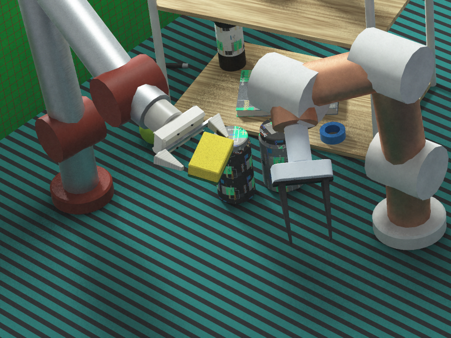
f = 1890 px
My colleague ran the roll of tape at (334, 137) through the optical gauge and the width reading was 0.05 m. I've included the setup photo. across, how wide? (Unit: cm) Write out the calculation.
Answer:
True size: about 5.0 cm (given)
So the width is 5.0 cm.
